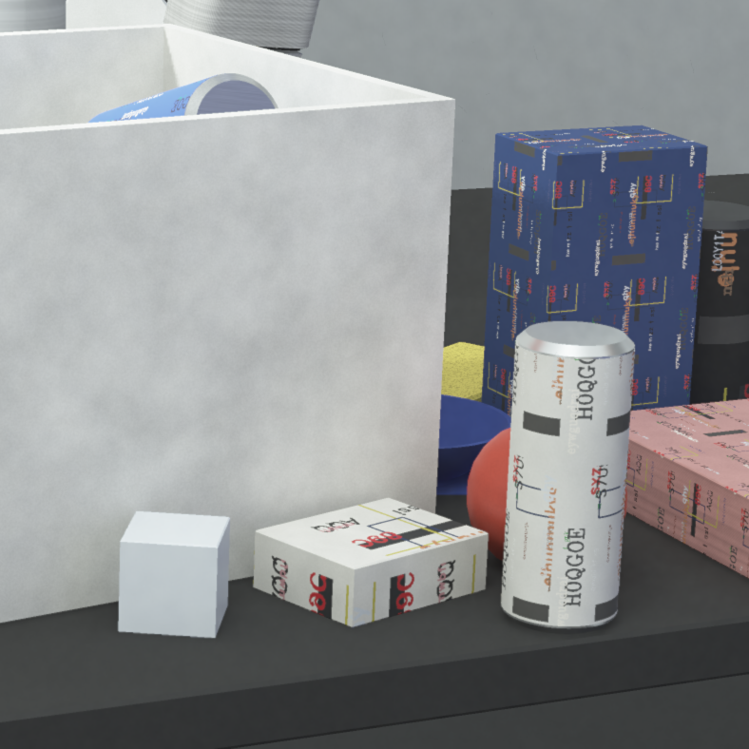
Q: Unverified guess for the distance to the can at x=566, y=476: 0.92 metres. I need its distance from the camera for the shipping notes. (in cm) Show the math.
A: True span ≈ 14.0 cm
Edges: (558, 633), (576, 321)
Apparent span = sqrt((576 - 558)^2 + (633 - 321)^2) = 313 px
Focal length ≈ 2860 px
Distance from the camera = focal length * true span / apparent span = 2860 * 14.0 / 313 = 127.9 cm
